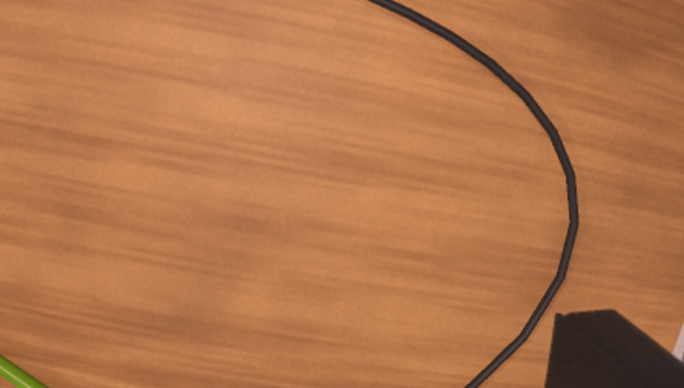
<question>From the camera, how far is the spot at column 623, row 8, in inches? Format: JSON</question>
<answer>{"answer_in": 7.9}</answer>
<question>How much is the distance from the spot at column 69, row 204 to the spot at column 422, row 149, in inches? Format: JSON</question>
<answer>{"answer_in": 4.3}</answer>
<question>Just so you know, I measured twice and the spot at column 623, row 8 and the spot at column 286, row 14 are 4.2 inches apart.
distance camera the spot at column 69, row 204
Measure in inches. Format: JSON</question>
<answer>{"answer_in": 7.1}</answer>
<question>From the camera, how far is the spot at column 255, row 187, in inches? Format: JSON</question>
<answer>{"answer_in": 7.3}</answer>
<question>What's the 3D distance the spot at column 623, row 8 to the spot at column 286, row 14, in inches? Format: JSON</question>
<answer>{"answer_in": 4.2}</answer>
